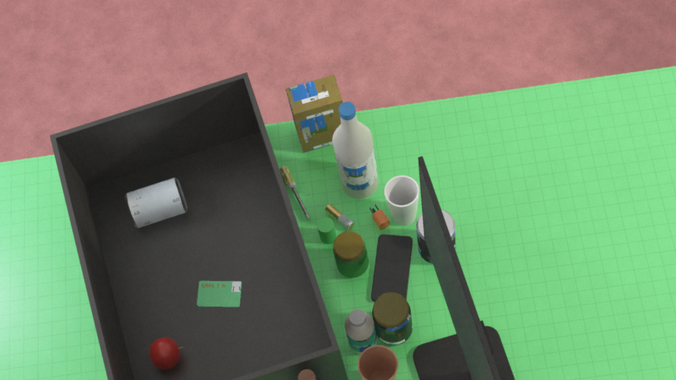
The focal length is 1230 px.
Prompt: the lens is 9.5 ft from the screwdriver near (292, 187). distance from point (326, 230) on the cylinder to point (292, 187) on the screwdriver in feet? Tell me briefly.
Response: Straight line: 0.6 ft.

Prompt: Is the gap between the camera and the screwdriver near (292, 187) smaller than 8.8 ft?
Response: no

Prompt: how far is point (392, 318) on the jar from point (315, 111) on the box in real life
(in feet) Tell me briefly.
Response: 1.7 ft

